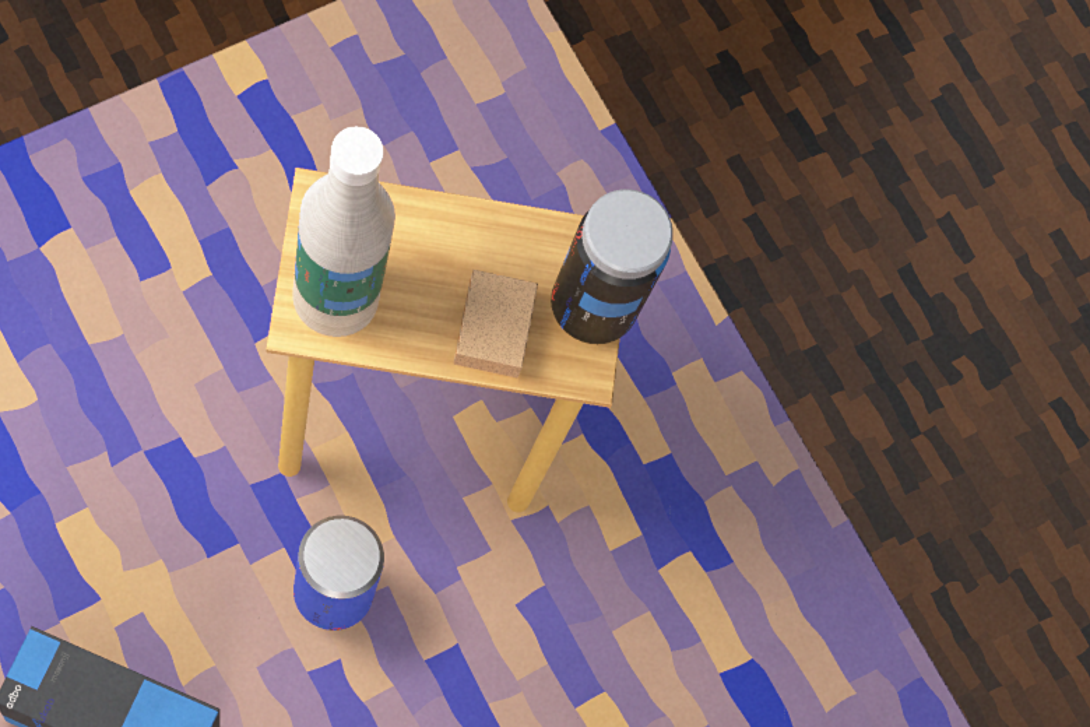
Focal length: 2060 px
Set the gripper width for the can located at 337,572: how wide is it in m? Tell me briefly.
Around 0.06 meters, I'd say.

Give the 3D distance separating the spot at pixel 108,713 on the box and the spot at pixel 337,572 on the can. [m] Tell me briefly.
~0.2 meters

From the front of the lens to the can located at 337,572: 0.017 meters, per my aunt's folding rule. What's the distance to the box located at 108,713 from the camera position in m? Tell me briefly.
I'd say 1.56 meters.

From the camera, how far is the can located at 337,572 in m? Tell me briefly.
About 1.57 meters, going by the photo. Is 0.017 meters a typo?

